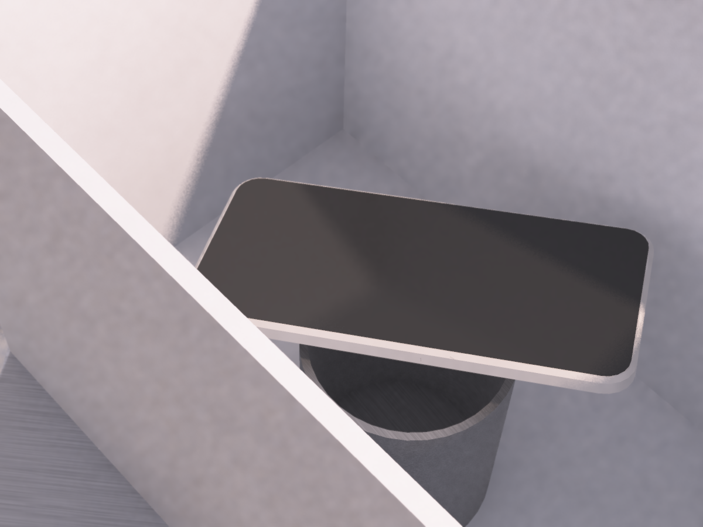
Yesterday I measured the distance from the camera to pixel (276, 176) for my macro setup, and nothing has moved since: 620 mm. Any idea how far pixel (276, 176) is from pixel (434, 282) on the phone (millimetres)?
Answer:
It comes to 182 mm.
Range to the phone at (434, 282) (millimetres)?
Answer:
456 mm from the camera.
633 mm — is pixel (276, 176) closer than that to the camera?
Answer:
Yes.
